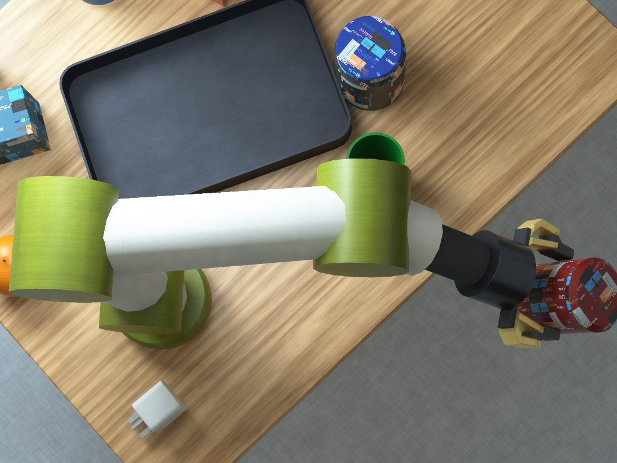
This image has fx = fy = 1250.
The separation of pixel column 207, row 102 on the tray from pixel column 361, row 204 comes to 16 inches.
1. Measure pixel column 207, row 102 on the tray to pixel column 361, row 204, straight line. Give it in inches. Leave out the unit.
16
